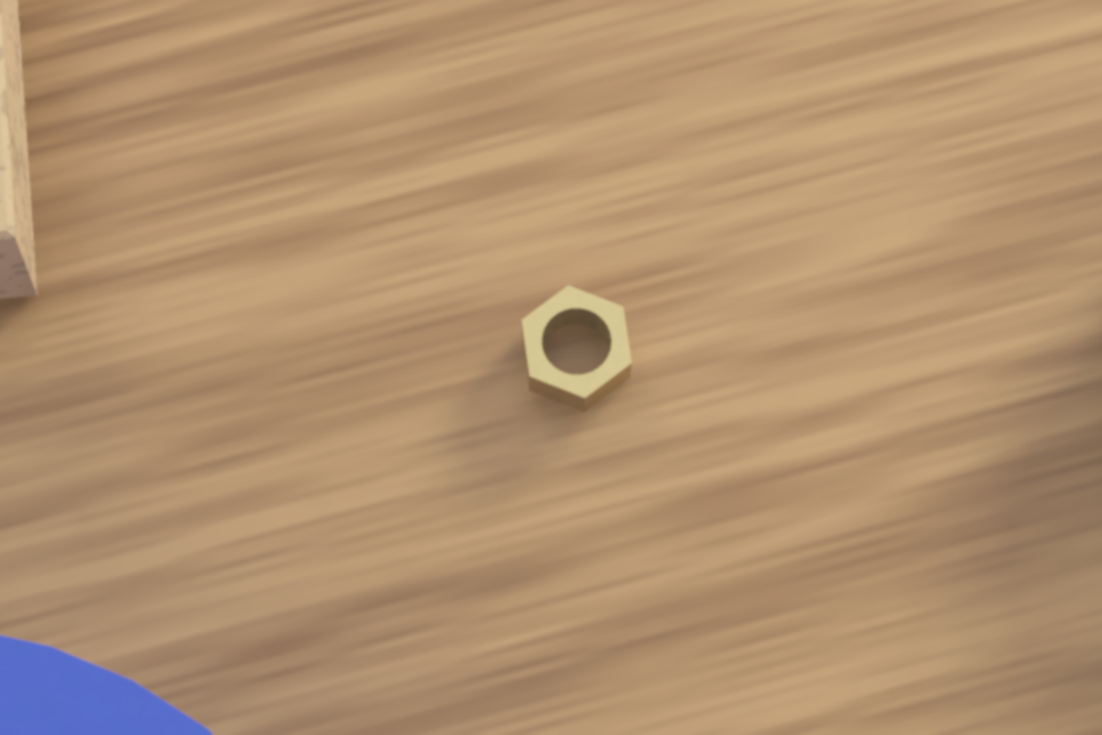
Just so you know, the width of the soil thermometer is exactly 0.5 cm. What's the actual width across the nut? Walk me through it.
Depth: about 47.4 cm
Opposite edges: (525, 355), (629, 341)
Size in pixels = sqrt((629 - 525)^2 + (355 - 341)^2) = 105 px
Focal length: about 3800 px
True size = depth * size in pixels / focal length = 47.4 * 105 / 3800 = 1.3 cm
